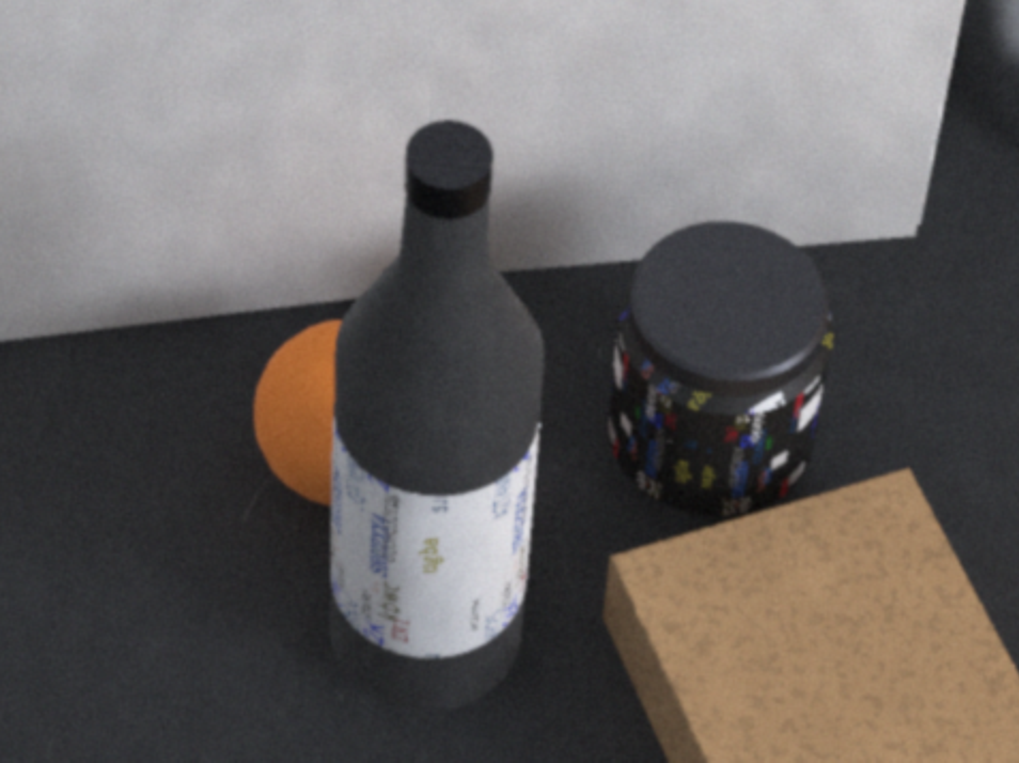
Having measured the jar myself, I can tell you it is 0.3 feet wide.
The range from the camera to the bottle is 5.1 feet.
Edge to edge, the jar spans 0.3 feet.
